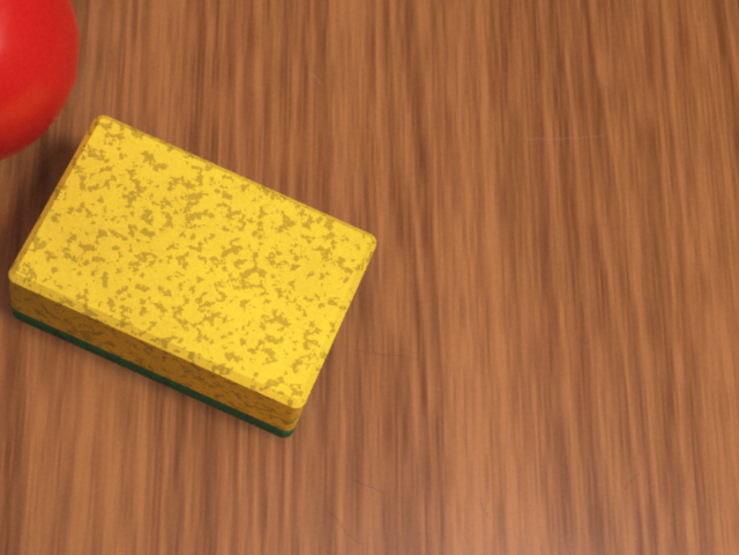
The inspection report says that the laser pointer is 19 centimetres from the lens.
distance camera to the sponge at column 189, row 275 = 43.8 centimetres
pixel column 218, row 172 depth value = 45.1 centimetres
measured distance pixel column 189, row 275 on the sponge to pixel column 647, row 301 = 14.5 centimetres
